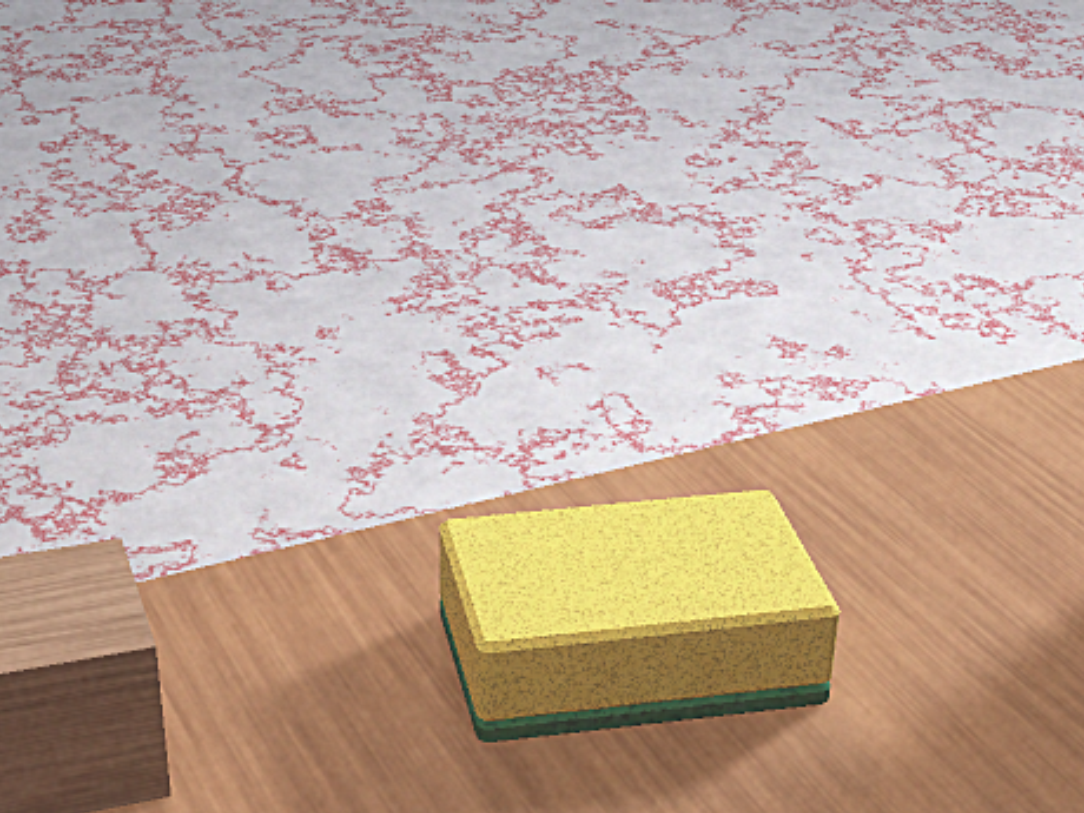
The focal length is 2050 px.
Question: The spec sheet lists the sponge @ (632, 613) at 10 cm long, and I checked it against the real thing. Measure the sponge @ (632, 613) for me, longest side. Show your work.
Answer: Physical size = 10.0 cm (given)
There's nothing to calculate: the length is 10.0 cm.
